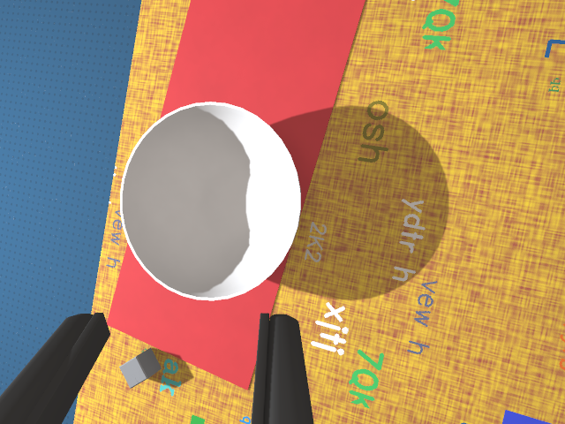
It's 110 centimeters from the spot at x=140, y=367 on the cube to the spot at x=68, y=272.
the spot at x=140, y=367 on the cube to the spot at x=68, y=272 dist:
110 centimeters.
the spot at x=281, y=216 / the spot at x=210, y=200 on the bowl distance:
9.1 centimeters.
